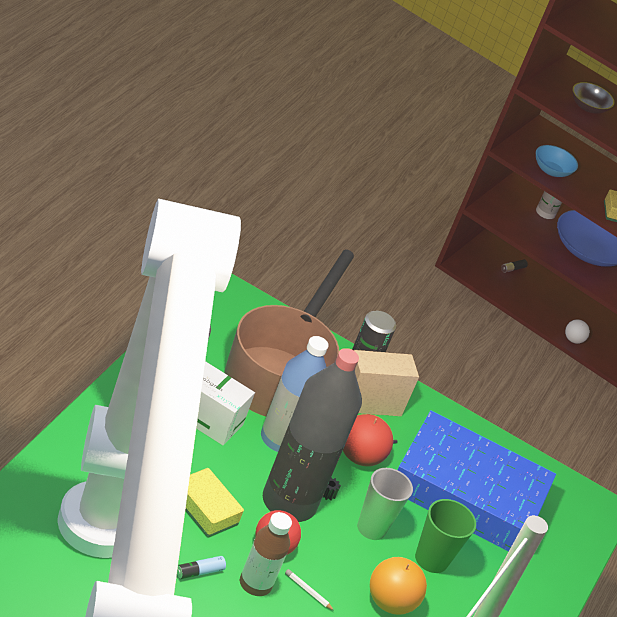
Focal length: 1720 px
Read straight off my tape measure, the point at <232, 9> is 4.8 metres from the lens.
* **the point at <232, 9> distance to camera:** 4.8 metres
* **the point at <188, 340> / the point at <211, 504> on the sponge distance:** 0.62 metres
